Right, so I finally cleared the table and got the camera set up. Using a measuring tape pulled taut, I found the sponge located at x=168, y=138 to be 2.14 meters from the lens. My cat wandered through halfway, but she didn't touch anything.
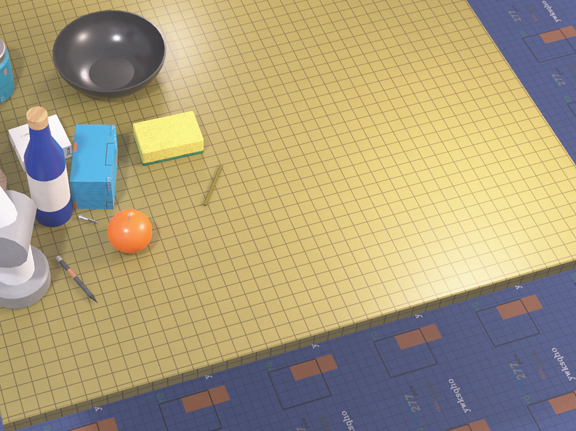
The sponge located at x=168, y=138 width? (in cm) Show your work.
Distance from the camera: about 214.0 cm (your figure)
Opposite edges: (163, 117), (173, 159)
Apparent size = sqrt((173 - 163)^2 + (159 - 117)^2) = 43 px
Focal length: about 1210 px
True size = distance from the camera * apparent size / focal length = 214.0 * 43 / 1210 = 7.6 cm
